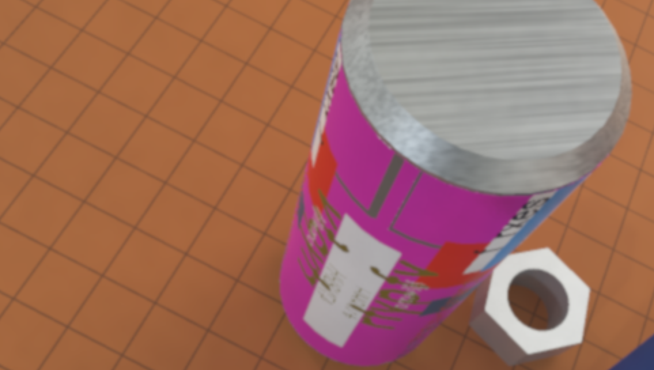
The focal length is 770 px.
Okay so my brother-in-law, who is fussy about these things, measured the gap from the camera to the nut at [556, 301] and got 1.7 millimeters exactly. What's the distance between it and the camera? It looks closer to 249 millimeters, so I'd double-check that 1.7 millimeters.
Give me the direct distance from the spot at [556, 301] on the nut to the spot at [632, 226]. roughly 50 millimeters
